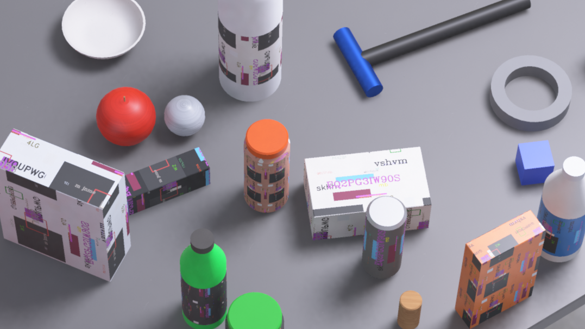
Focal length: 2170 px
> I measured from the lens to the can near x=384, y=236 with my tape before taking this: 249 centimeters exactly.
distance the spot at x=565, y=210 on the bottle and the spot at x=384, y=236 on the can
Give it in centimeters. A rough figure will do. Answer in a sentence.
I get 21 centimeters.
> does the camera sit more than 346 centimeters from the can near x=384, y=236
No
